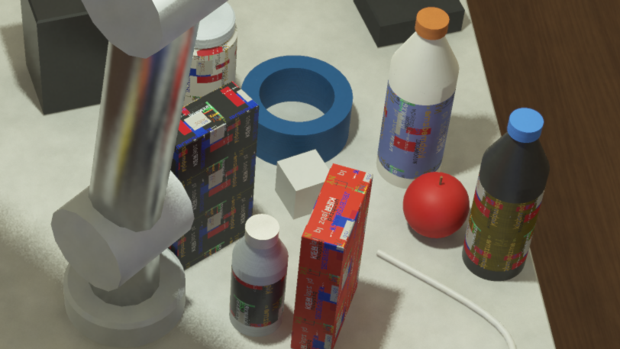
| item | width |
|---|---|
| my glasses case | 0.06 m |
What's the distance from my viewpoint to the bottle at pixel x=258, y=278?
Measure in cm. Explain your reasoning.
Physical size ~ 4.9 cm
Edge pixels: (231, 273), (285, 277)
Size in pixels = sqrt((285 - 231)**2 + (277 - 273)**2) = 54 px
Focal length ~ 1700 px
Distance from the camera = focal length * physical size / size in pixels = 1700 * 4.9 / 54 = 154.3 cm
